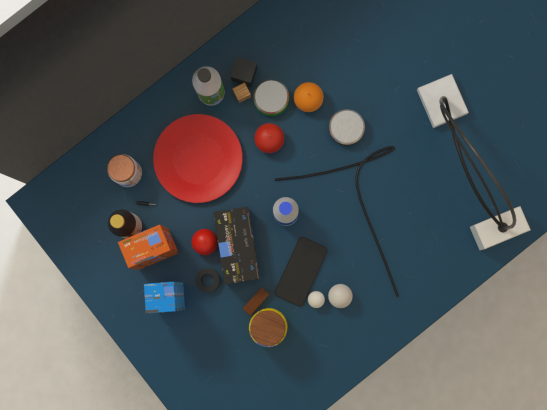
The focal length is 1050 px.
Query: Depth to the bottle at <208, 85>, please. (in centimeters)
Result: 237 cm.
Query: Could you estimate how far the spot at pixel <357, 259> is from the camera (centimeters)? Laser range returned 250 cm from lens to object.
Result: 250 cm.
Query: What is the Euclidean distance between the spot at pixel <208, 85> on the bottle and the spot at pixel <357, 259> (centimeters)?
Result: 55 cm.
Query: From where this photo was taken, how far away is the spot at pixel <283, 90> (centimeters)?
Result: 250 cm.
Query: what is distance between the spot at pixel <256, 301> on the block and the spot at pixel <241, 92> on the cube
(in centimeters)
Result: 50 cm.
